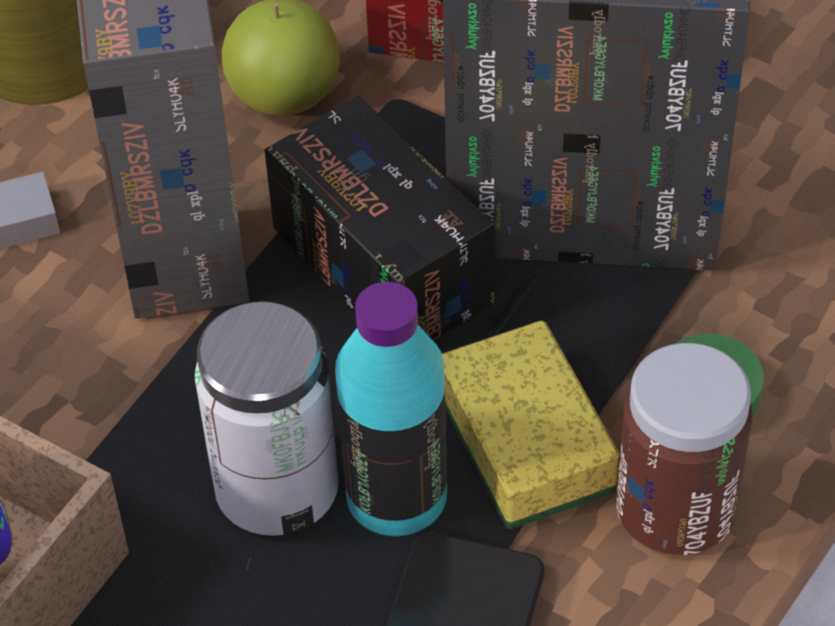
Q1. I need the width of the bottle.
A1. 2.1 in

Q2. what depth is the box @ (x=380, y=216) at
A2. 47.9 in

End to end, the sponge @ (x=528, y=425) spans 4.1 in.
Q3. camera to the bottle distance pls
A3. 42.6 in

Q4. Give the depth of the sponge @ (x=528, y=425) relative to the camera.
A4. 46 in

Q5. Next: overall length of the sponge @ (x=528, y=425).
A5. 4.1 in

